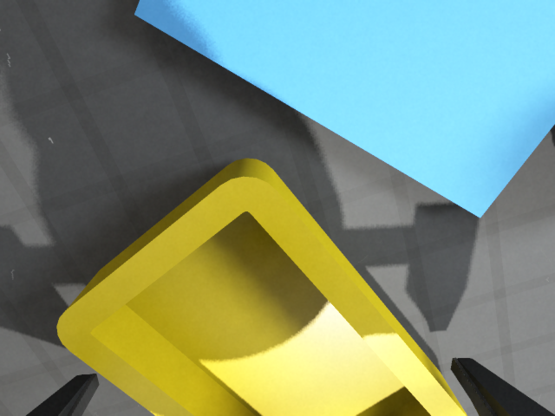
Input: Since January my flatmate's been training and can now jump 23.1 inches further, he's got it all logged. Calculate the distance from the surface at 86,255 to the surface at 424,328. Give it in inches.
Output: 4.2 inches.
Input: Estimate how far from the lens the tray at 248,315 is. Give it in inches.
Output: 4.1 inches.
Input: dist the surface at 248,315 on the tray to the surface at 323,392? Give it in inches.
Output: 1.6 inches.
